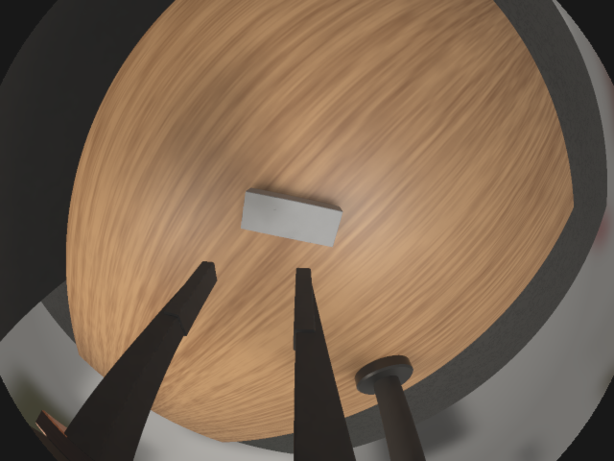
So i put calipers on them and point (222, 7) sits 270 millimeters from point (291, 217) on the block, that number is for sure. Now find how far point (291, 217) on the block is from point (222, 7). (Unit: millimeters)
270 millimeters
